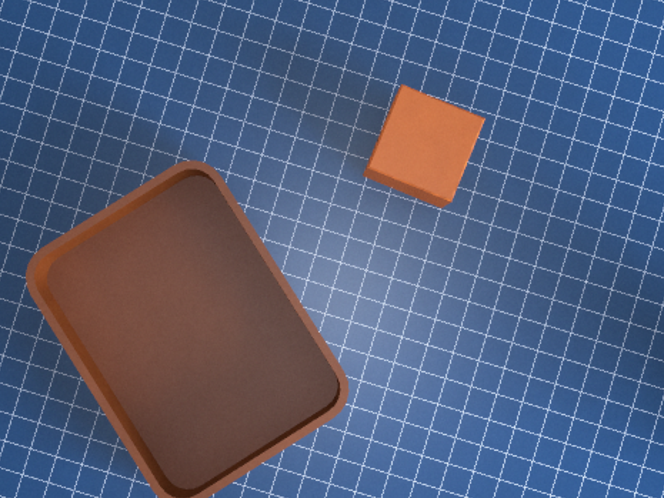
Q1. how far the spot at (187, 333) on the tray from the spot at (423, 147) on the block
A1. About 16.3 cm.

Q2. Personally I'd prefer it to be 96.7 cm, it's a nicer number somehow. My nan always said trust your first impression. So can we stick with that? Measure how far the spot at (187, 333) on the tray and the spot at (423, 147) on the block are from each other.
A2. About 16.3 cm.

